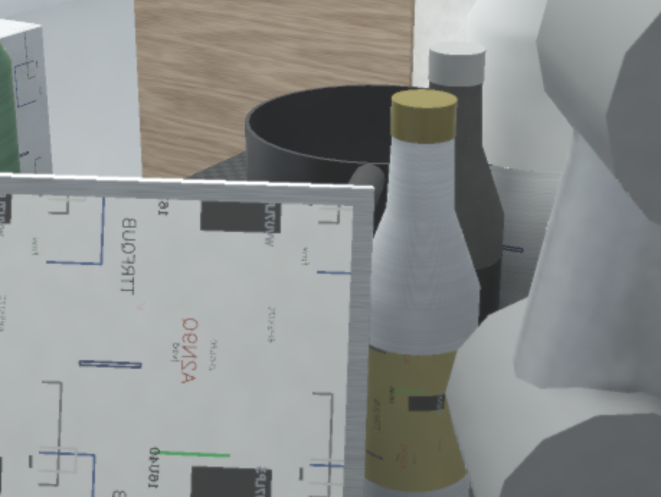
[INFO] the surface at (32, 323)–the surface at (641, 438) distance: 10.9 inches
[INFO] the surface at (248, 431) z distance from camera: 22.1 inches
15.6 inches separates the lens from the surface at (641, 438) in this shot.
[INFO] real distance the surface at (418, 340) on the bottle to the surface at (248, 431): 3.3 inches
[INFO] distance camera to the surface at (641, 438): 15.6 inches
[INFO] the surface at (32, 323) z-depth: 20.7 inches
